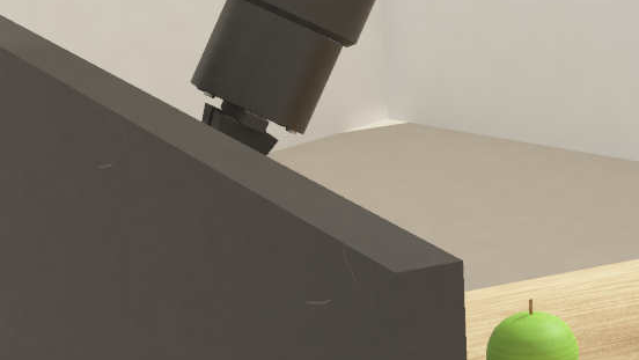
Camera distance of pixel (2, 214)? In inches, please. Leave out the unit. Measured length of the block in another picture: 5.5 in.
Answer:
38.9
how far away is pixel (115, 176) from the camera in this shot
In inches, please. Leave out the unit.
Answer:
32.9
